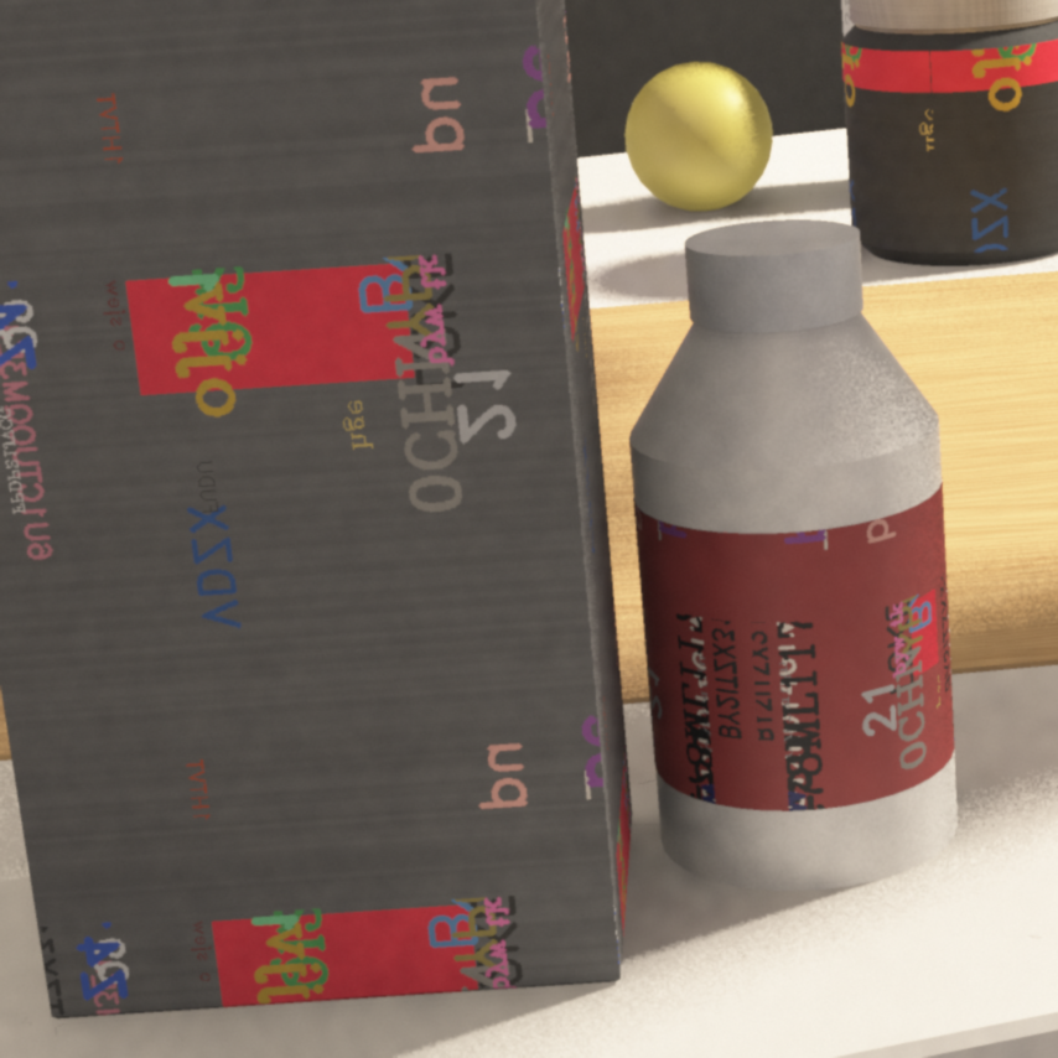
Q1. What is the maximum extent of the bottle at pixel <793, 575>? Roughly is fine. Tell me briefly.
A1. Roughly 12 cm.

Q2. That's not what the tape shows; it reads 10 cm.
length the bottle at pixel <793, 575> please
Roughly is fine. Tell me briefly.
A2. 10 cm.

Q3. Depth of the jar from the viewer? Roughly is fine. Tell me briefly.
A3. 81 cm from the camera.

